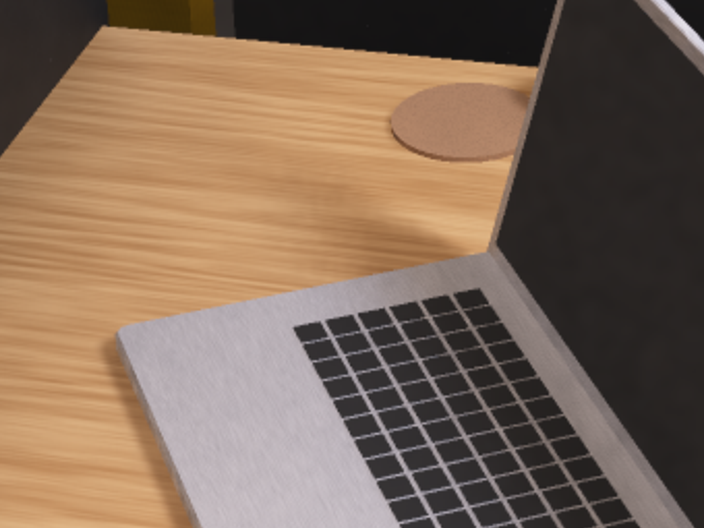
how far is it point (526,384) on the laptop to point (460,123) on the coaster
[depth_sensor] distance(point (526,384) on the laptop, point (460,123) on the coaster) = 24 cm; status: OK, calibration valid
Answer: No need to estimate: it's 24 cm.
